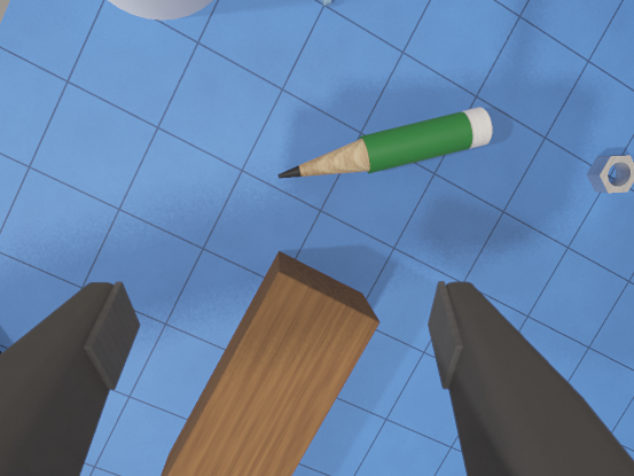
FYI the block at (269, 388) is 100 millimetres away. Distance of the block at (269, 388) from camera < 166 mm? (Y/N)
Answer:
Y.
